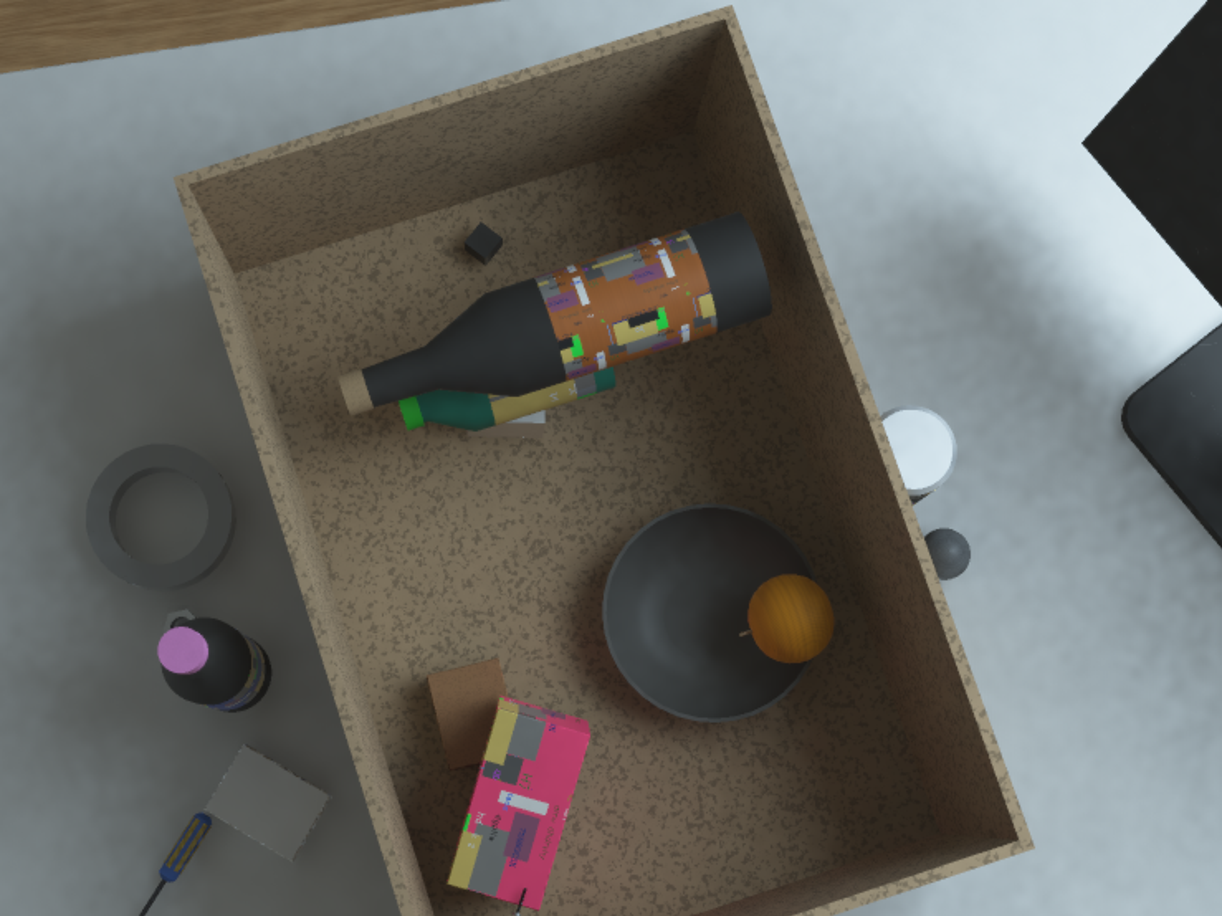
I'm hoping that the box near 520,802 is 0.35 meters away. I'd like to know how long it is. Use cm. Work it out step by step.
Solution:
Depth ~ 130.6 cm
Opposite edges: (492, 897), (546, 710)
Apparent size = sqrt((546 - 492)**2 + (897 - 710)**2) = 195 px
Focal length ~ 1850 px
Actual size = depth * apparent size / focal length = 130.6 * 195 / 1850 = 13.8 cm
